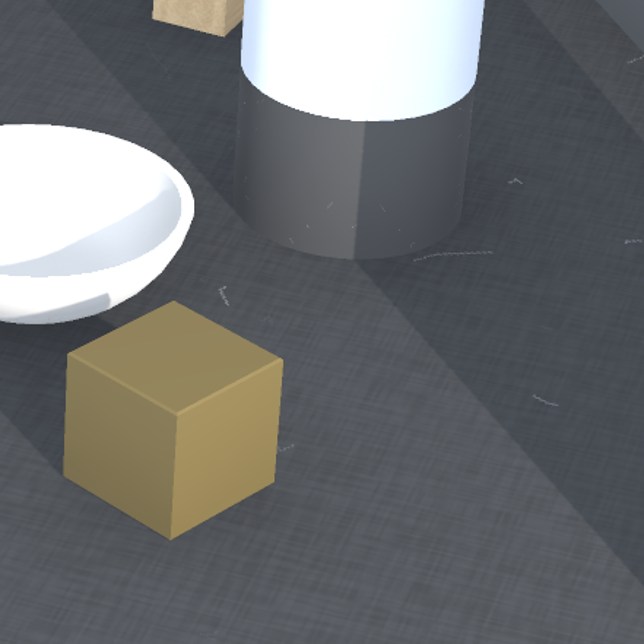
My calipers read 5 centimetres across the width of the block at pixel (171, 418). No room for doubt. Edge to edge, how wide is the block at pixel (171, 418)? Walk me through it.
True size = 5.0 cm (from the question)
So the width is 5.0 cm.
